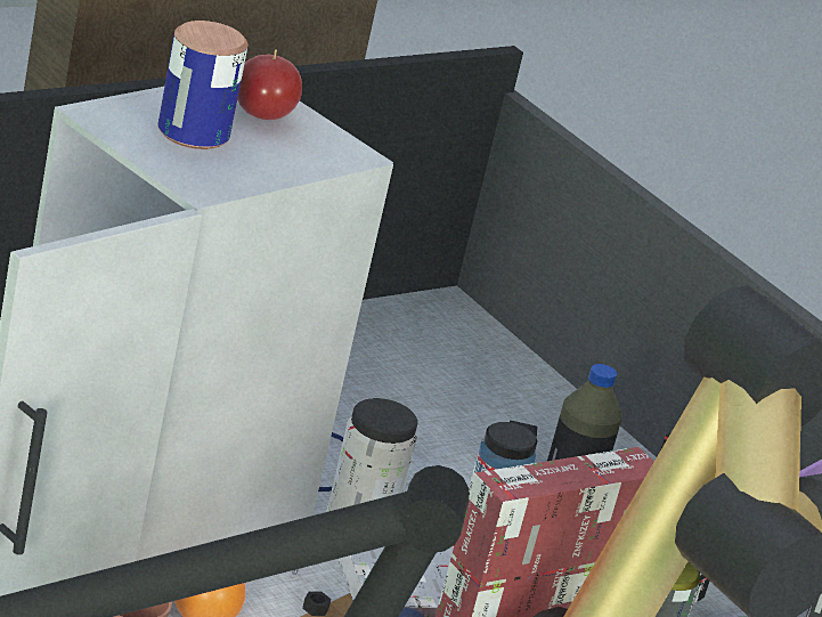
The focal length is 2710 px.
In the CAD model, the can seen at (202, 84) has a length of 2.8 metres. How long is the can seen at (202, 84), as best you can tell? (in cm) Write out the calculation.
2.8 metres can't be right, so I'll go by the picture.
Distance from the camera ≈ 270.1 cm
Opposite edges: (191, 147), (214, 22)
Apparent span = √((214 − 191)² + (147 − 22)²) = 127 px
Physical span = distance from the camera × apparent span ÷ focal length = 270.1 × 127 ÷ 2710 = 12.7 cm
